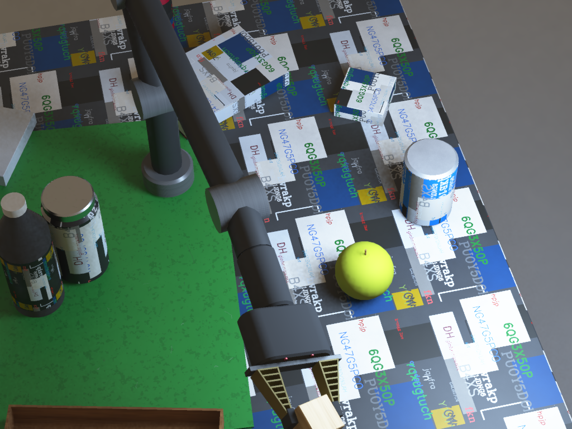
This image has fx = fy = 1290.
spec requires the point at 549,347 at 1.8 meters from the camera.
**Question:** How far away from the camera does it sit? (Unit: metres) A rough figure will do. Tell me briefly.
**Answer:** The depth is 2.6 meters.

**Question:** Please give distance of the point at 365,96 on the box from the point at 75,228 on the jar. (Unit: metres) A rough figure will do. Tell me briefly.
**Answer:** They're about 0.5 meters apart.

